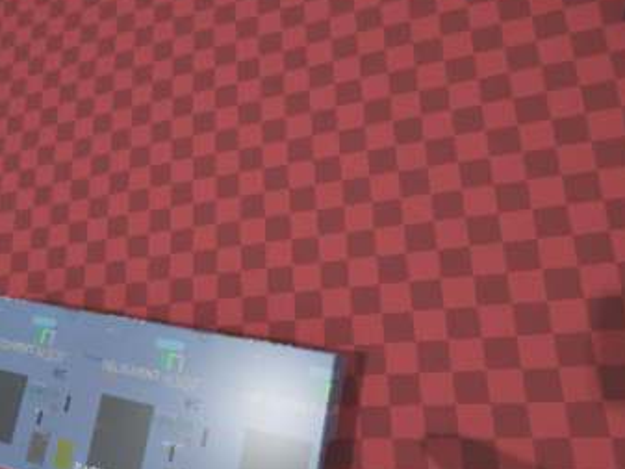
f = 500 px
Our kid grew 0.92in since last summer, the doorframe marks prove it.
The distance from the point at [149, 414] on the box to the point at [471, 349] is 5.3in.
